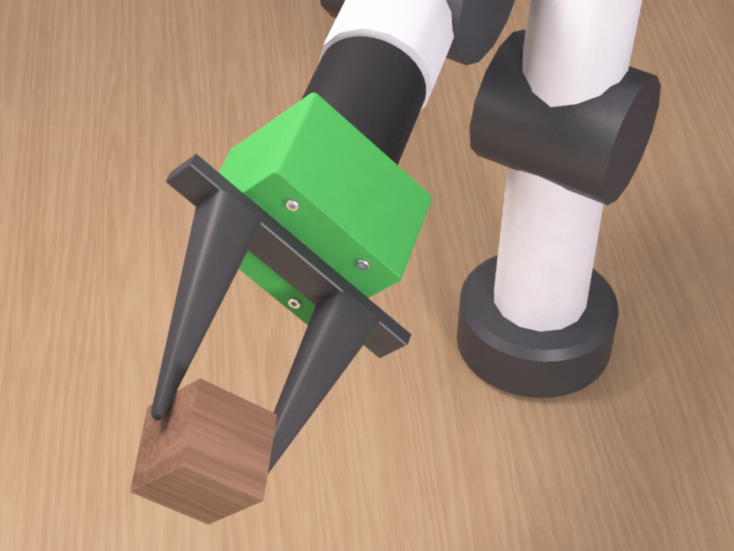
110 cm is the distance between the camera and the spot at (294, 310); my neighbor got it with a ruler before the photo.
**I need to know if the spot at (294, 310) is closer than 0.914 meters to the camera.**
no

